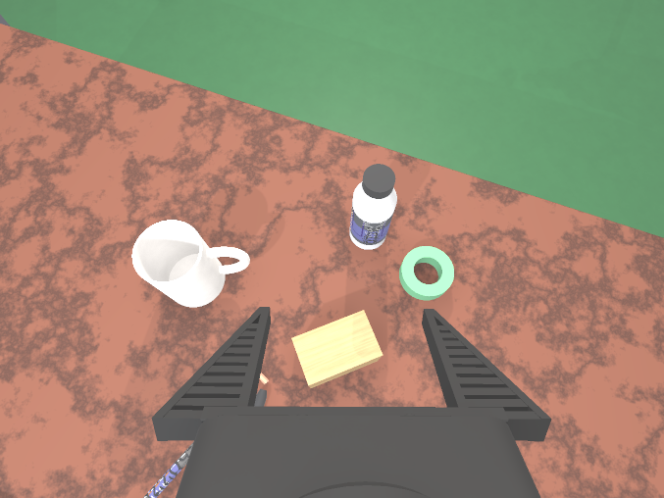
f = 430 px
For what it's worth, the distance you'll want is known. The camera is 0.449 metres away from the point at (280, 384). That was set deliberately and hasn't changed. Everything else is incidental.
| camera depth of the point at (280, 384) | 0.449 metres |
